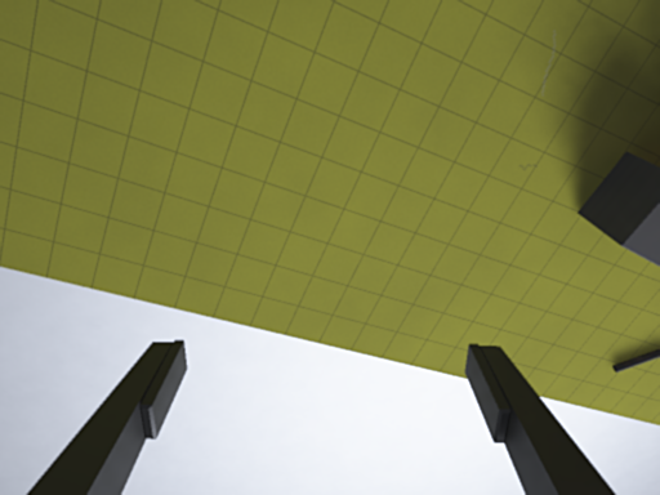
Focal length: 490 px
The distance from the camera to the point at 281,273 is 19 cm.
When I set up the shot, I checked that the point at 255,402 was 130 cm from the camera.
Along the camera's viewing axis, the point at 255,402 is 130 cm out.
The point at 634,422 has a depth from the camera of 157 cm.
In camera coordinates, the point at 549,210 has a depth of 19.4 cm.
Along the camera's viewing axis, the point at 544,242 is 20.1 cm out.
